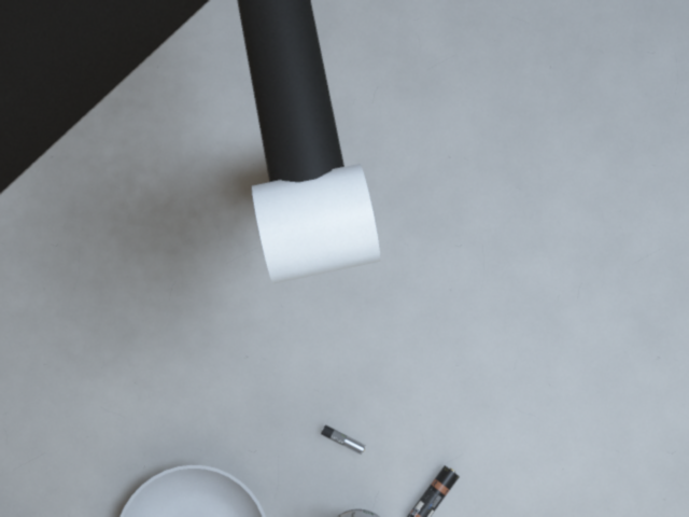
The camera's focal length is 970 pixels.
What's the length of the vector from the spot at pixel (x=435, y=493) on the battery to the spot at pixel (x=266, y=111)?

about 0.526 m

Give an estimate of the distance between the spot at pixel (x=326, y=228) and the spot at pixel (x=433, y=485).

about 0.511 m

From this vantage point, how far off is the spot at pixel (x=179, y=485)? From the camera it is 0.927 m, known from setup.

0.927 m

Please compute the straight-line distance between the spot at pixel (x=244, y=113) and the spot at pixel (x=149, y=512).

about 0.407 m

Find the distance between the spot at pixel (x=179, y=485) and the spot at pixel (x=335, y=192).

about 0.529 m

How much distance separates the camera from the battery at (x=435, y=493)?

about 0.924 m

